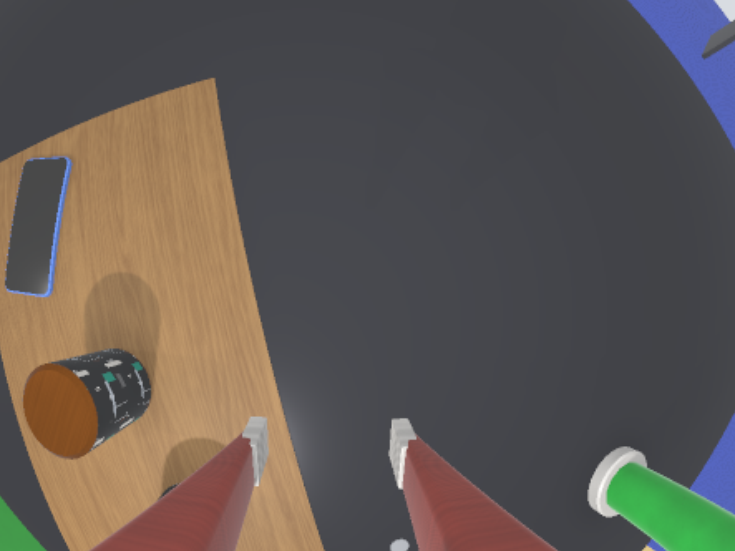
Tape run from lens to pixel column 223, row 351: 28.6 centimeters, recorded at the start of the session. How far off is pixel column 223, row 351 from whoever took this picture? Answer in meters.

0.286 m

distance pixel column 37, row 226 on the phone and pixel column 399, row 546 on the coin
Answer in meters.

0.445 m

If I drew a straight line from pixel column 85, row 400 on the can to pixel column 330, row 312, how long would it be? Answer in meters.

0.19 m

